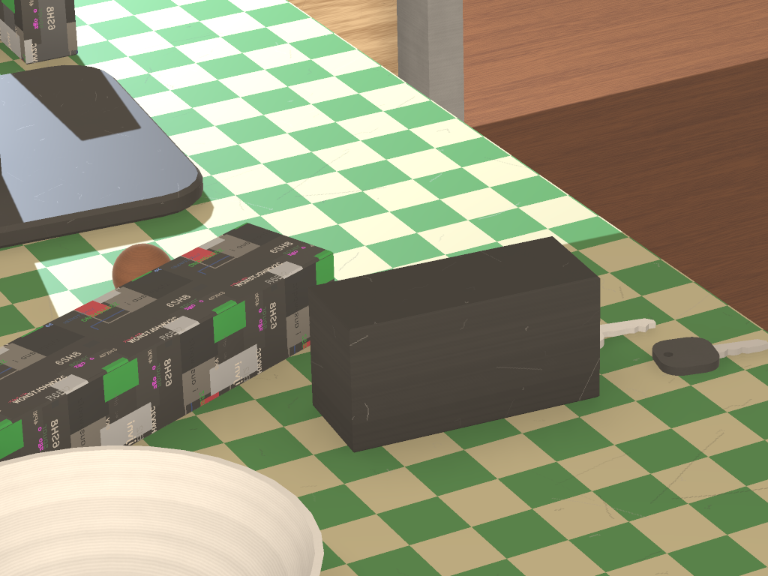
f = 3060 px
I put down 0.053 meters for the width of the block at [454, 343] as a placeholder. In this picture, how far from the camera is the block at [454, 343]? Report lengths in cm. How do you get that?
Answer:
Real size ≈ 6.5 cm
Edges: (439, 259), (473, 424)
Apparent size = √((473 - 439)² + (424 - 259)²) = 168 px
Depth = focal length · real size / apparent size = 3060 · 6.5 / 168 = 118.4 cm
